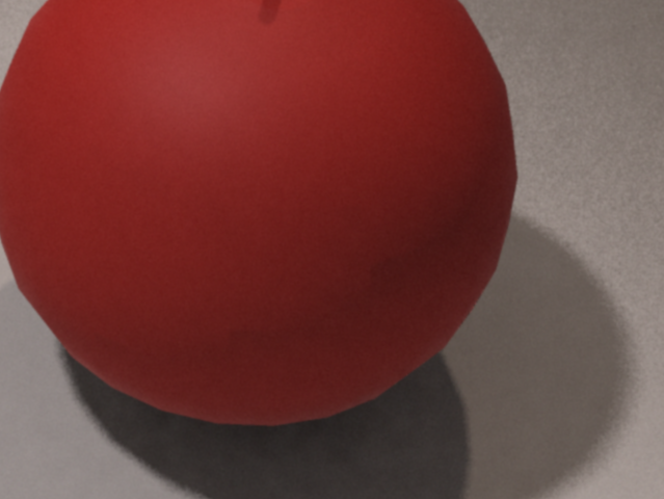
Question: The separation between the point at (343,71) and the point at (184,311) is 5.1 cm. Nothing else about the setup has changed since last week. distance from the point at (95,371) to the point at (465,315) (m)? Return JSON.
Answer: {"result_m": 0.069}

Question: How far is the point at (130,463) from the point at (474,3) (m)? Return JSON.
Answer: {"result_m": 0.152}

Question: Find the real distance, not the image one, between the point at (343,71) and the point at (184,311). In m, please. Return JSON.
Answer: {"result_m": 0.051}

